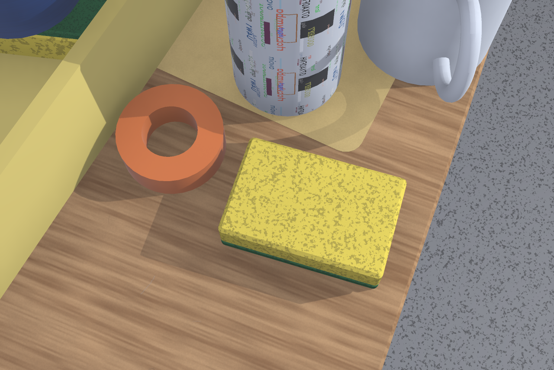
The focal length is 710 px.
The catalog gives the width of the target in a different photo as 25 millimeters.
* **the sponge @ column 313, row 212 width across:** 61 millimeters
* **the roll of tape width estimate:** 61 millimeters
